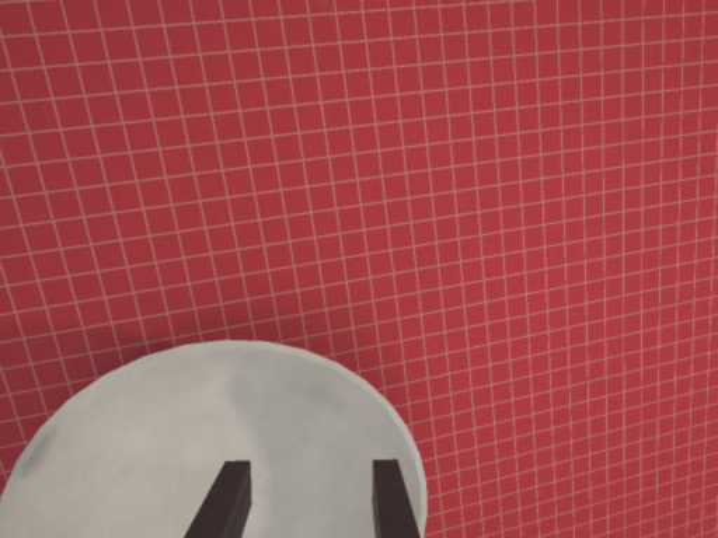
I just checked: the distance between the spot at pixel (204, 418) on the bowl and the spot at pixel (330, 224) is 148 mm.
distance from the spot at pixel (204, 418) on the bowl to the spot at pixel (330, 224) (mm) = 148
